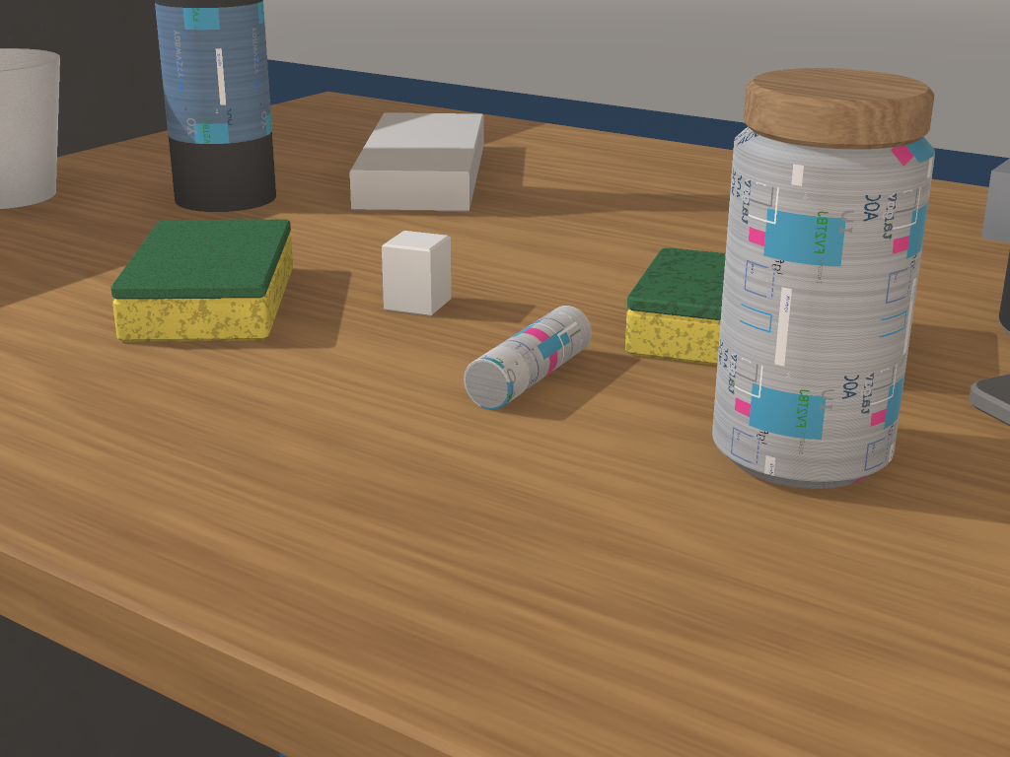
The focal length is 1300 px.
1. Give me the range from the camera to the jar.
approximately 412 millimeters
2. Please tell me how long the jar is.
approximately 141 millimeters
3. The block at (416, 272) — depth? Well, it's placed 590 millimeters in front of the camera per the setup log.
590 millimeters
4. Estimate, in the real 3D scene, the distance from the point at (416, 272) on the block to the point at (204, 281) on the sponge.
approximately 94 millimeters
